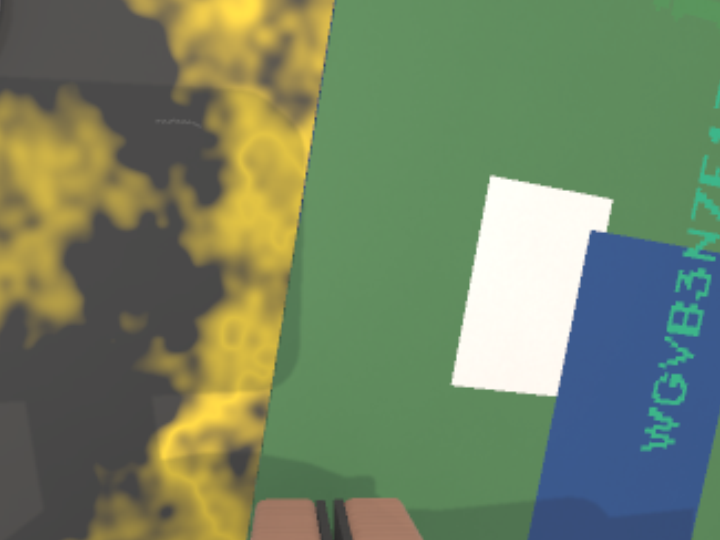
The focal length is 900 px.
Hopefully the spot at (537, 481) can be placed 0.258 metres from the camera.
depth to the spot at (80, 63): 0.1 metres
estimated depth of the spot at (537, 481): 0.131 metres
